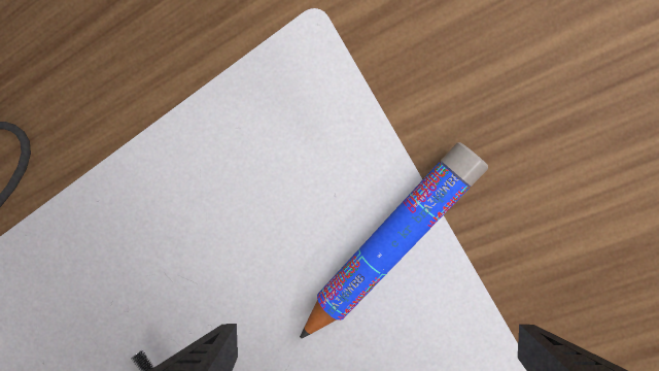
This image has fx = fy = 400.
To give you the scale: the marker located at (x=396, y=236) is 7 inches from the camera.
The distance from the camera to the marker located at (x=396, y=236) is 7 inches.
